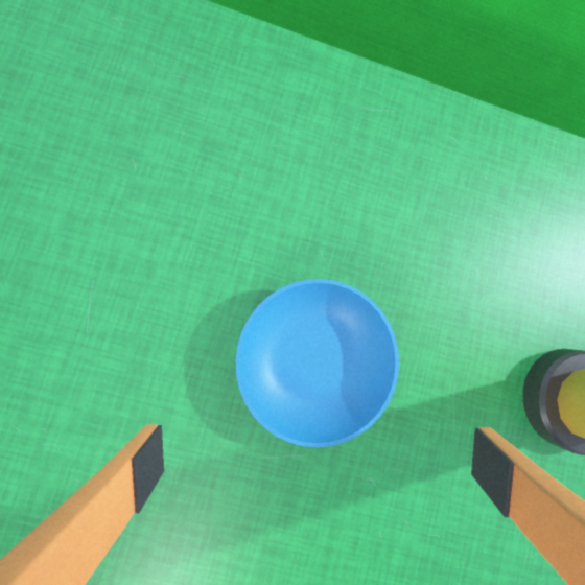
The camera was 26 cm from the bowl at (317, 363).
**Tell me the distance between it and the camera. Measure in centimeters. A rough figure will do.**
26 cm

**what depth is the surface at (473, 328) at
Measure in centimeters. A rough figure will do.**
28 cm

